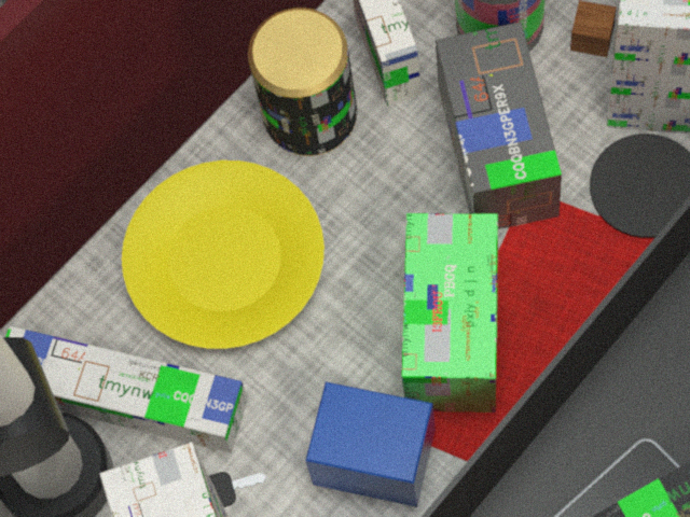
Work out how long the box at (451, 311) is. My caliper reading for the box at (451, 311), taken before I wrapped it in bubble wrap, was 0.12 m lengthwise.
0.12 m

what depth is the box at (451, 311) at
1.19 m

